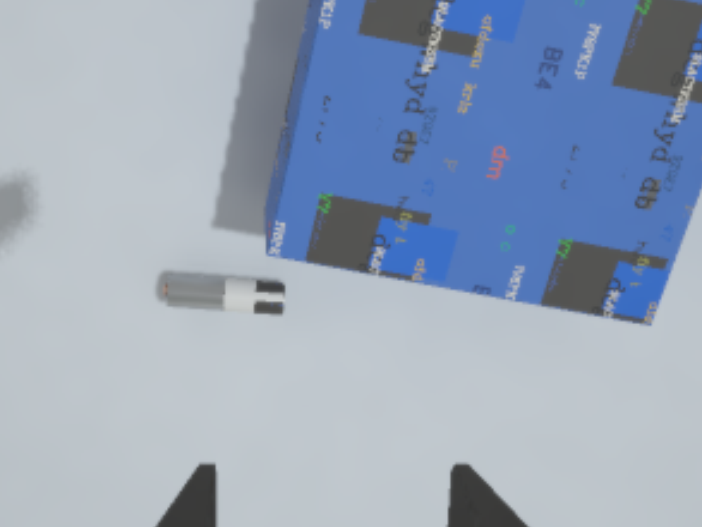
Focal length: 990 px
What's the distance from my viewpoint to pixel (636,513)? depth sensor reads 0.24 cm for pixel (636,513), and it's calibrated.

Roughly 49 cm. The 0.24 cm figure must have the wrong number or unit.

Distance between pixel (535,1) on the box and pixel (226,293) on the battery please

17.1 cm

